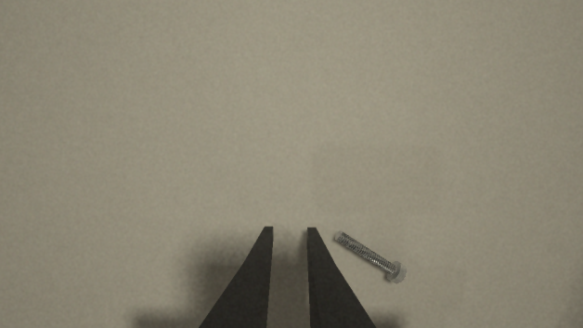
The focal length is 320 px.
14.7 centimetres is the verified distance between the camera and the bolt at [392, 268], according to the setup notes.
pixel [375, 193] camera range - 14.5 centimetres
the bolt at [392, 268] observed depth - 14.7 centimetres
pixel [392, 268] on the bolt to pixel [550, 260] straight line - 8.1 centimetres
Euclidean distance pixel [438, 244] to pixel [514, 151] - 5.4 centimetres
